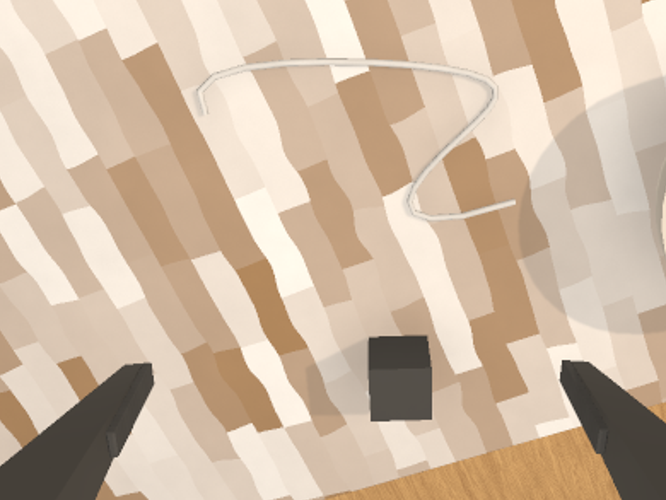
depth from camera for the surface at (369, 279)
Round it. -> 42 cm
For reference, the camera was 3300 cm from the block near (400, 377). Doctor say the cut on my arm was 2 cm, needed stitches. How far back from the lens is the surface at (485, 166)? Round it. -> 39 cm
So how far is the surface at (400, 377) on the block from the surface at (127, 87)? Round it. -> 23 cm
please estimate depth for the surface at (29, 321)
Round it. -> 45 cm
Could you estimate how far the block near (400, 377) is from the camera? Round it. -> That 3300 cm doesn't fit this picture. I'd estimate 40 cm.
